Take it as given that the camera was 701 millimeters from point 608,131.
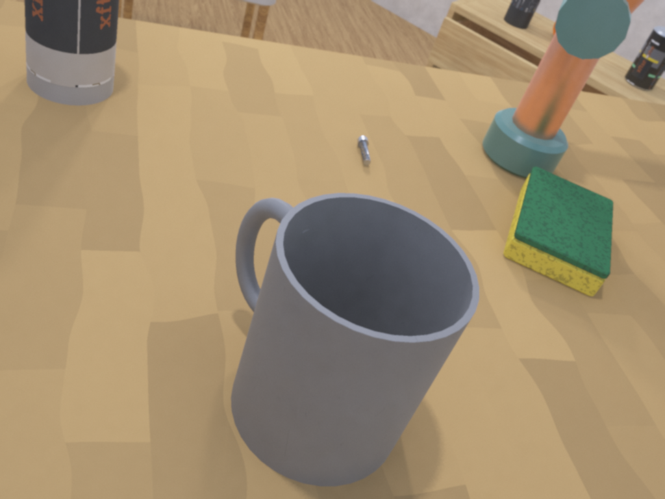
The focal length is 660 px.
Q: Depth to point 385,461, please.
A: roughly 323 millimeters
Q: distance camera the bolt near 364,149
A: roughly 524 millimeters
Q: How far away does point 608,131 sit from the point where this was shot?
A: 701 millimeters
